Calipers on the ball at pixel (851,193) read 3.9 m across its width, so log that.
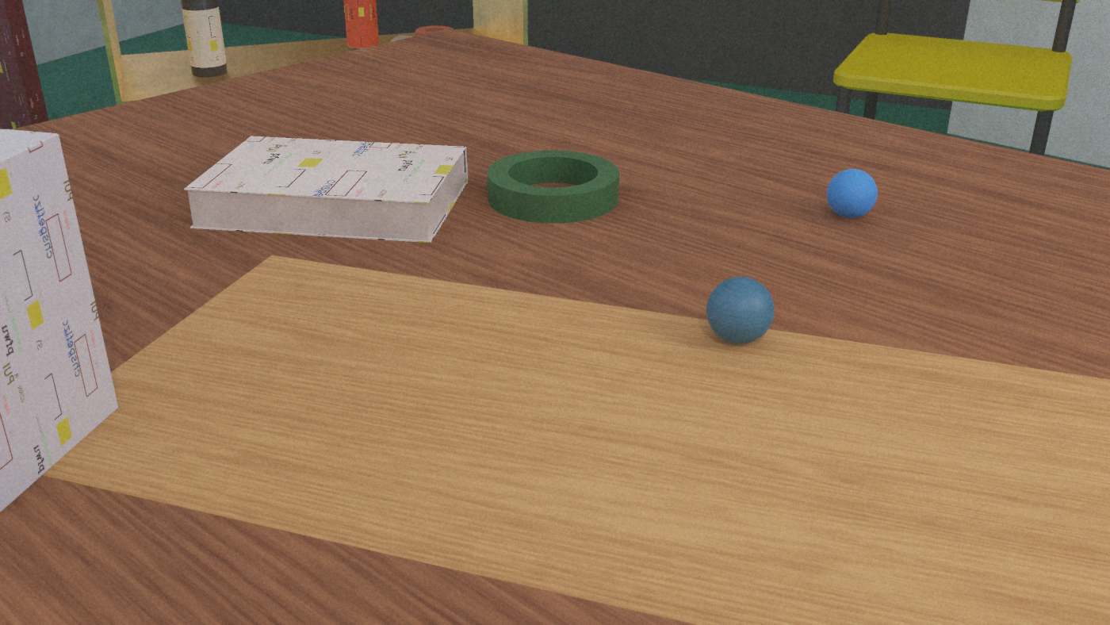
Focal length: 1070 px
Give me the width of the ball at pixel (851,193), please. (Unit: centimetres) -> 3.9 m can't be right. It looks like about 3.9 cm.
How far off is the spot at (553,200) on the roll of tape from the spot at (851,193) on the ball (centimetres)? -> about 23.8 cm
